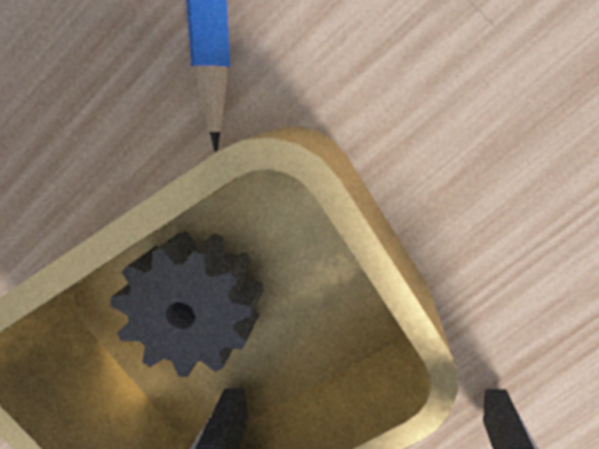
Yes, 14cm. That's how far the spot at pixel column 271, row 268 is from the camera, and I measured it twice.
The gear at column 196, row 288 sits 12.6cm from the camera.
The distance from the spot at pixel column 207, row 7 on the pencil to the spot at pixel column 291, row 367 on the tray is 10.3cm.
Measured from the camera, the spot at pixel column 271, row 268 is 14cm away.
